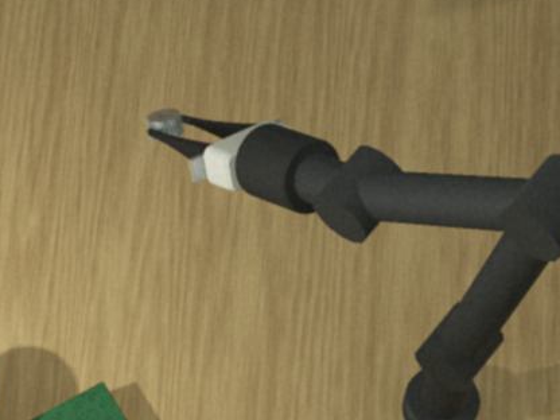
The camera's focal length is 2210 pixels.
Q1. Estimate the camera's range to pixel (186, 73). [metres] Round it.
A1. 2.5 m

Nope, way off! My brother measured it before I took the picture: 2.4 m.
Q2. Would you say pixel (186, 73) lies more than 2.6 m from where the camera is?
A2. No

